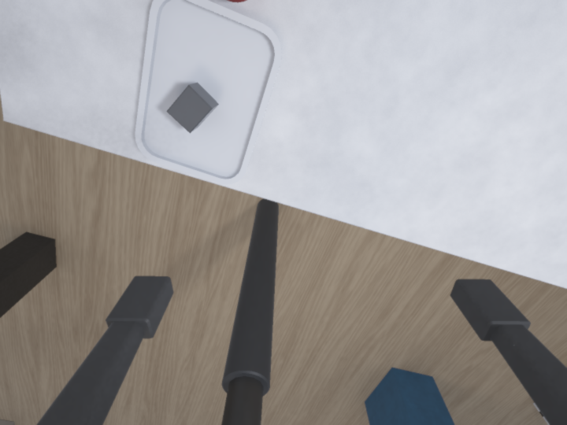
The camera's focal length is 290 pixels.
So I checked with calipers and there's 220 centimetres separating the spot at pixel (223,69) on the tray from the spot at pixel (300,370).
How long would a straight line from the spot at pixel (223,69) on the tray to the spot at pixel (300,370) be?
220 centimetres
